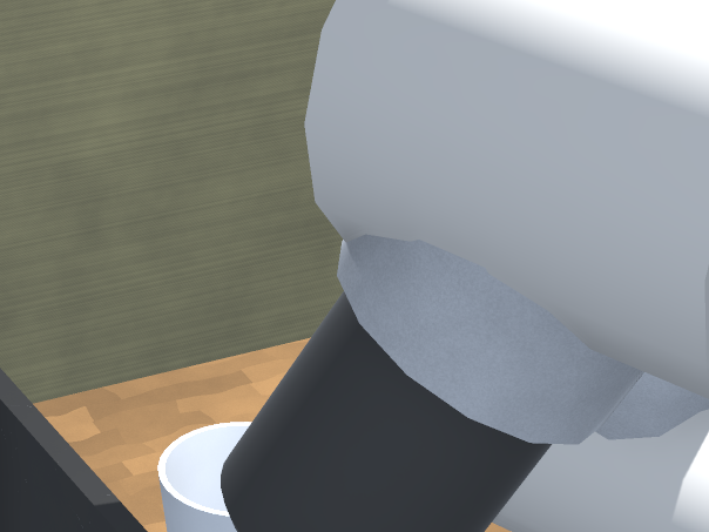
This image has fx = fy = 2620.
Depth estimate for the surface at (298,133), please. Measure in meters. Approx. 1.656 m.
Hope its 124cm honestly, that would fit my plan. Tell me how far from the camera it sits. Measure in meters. Approx. 1.656 m.
